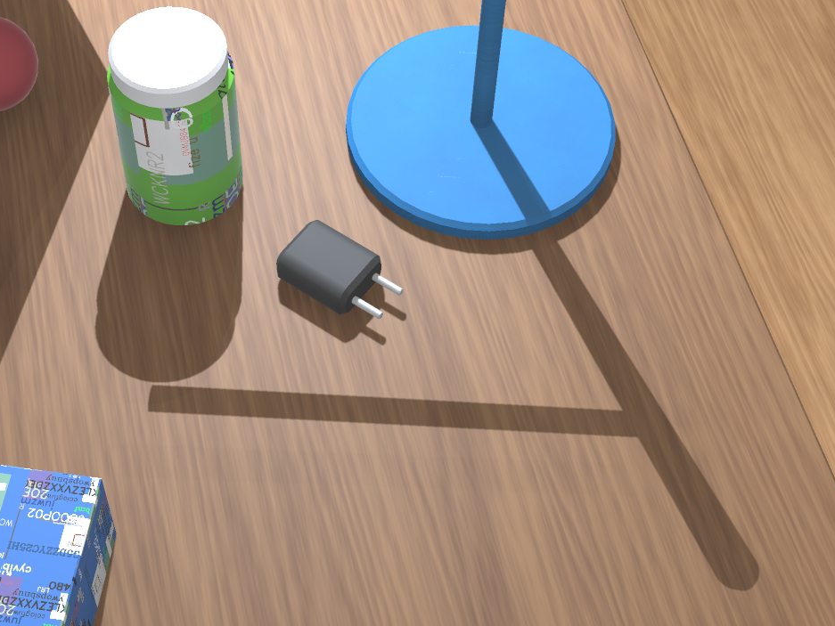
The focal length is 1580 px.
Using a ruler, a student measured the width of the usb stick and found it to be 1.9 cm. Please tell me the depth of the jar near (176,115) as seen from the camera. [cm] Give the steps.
Physical span ~ 6.5 cm
Endpoints: (115, 126), (236, 106)
Span in pixels = sqrt((236 - 115)**2 + (126 - 106)**2) = 123 px
Distance = focal length * physical span / span in pixels = 1580 * 6.5 / 123 = 83.5 cm
